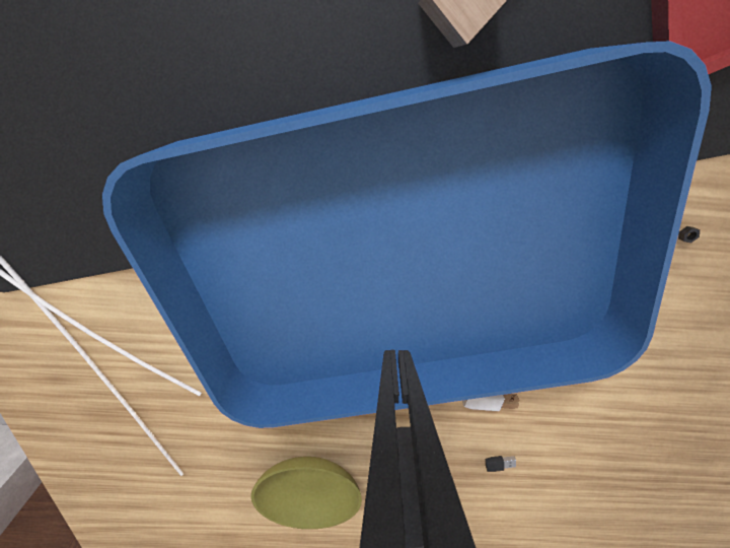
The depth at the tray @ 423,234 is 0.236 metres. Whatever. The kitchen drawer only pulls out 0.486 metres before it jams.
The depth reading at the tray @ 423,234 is 0.236 metres.
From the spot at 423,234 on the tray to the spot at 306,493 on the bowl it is 0.315 metres.
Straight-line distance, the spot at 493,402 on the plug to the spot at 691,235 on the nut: 0.186 metres.
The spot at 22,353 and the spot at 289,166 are 0.276 metres apart.
